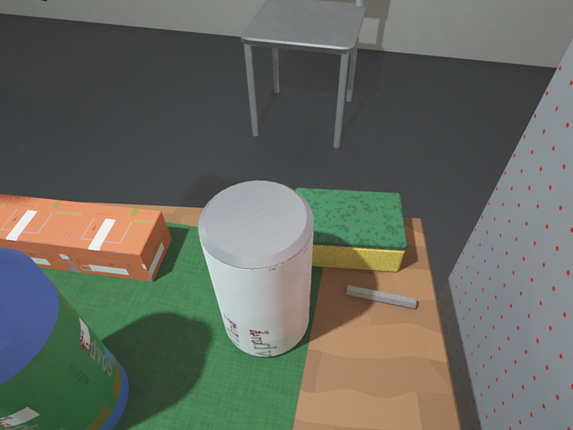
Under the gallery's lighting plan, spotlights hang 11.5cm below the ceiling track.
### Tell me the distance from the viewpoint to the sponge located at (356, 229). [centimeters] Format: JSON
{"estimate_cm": 32.8}

